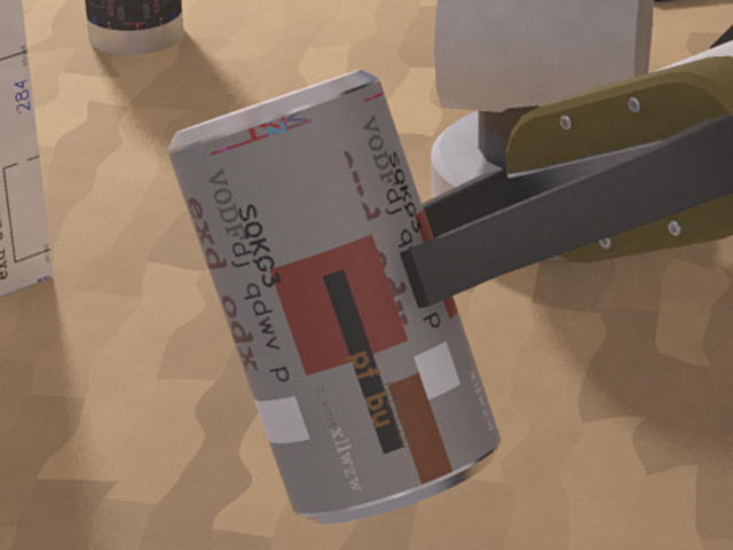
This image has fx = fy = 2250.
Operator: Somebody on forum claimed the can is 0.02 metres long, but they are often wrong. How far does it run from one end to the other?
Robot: 0.122 metres
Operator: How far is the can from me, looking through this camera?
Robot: 0.637 metres
